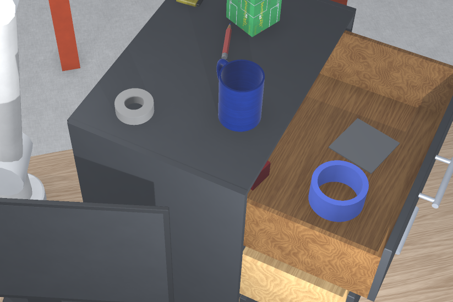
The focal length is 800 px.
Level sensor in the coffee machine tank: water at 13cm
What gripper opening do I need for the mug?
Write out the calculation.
Distance from the camera ≈ 122.5 cm
Endpoints: (219, 94), (262, 96)
Apparent size = √((262 − 219)² + (96 − 94)²) = 43 px
Physical size = distance from the camera × apparent size ÷ focal length = 122.5 × 43 ÷ 800 = 6.6 cm
